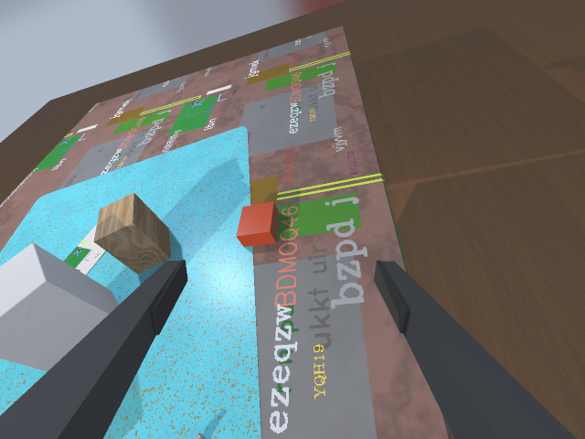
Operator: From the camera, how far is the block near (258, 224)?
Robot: 26.4cm from the camera.
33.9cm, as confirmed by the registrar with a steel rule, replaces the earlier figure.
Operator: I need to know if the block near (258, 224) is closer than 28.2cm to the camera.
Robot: no
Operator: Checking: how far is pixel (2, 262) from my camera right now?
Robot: That's 48.5cm.
